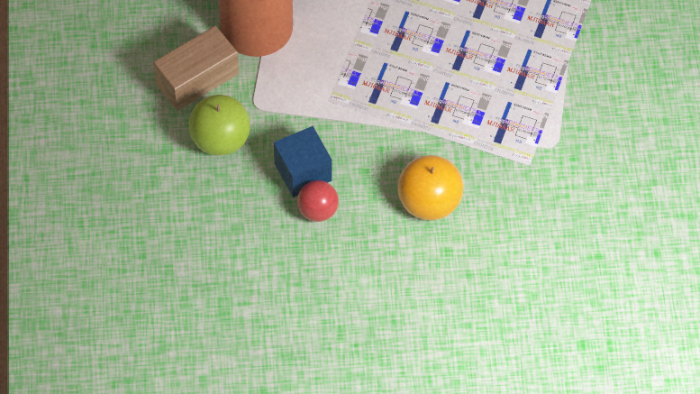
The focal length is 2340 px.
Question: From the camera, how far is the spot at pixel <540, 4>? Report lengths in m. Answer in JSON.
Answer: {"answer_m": 2.38}

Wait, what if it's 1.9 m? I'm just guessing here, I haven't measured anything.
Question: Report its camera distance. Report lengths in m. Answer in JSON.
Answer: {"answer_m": 2.38}

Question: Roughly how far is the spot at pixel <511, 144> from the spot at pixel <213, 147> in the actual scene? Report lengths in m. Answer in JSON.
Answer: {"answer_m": 0.29}

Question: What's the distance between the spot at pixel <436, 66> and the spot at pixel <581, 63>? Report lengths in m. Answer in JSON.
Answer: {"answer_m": 0.15}

